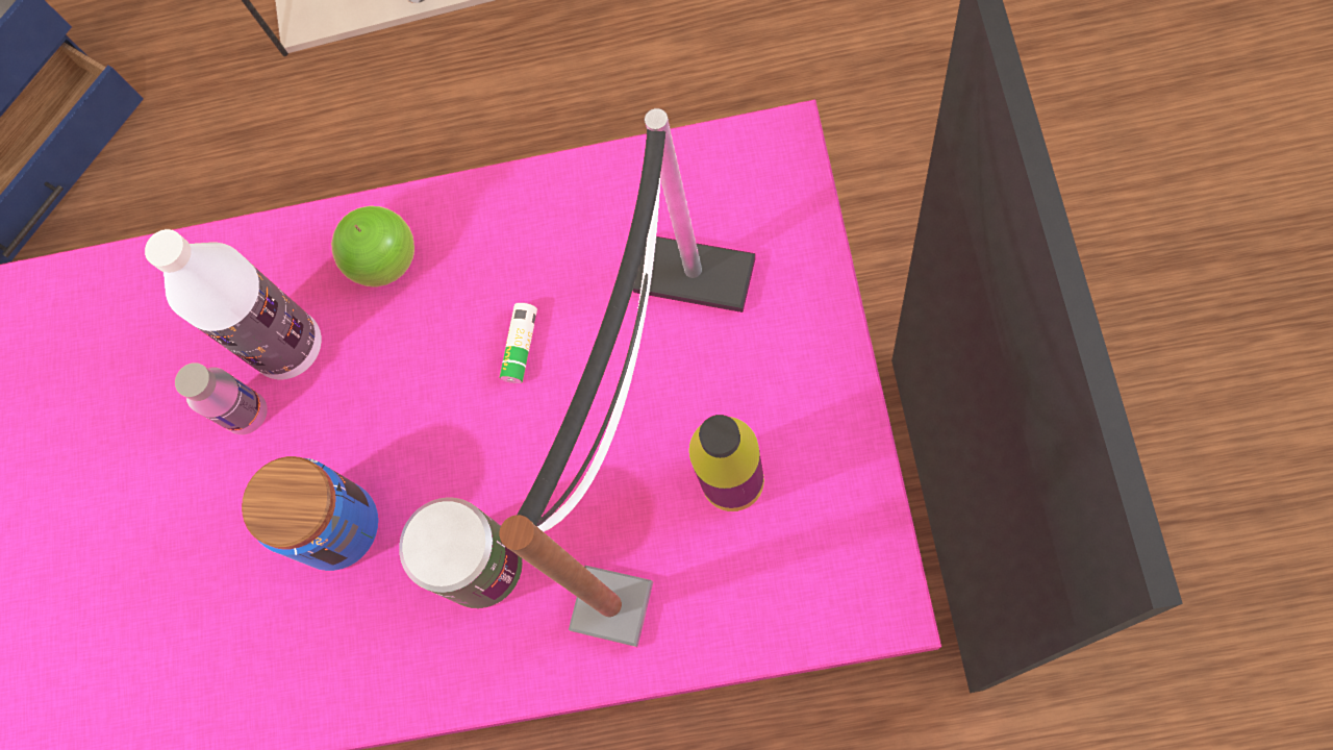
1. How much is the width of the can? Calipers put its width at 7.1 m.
I think there's been a mix-up: it looks like 7.1 centimeters, not 7.1 m.
